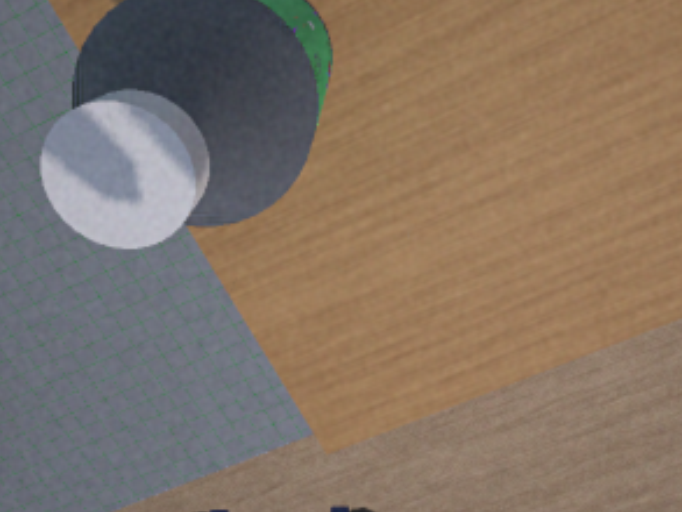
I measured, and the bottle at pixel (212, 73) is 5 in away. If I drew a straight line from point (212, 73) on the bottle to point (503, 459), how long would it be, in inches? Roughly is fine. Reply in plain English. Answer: It comes to 51 in.
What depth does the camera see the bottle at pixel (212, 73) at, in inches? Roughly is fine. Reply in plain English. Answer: 5 in, as you mentioned.
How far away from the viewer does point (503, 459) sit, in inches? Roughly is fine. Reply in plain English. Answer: That's 51 in.
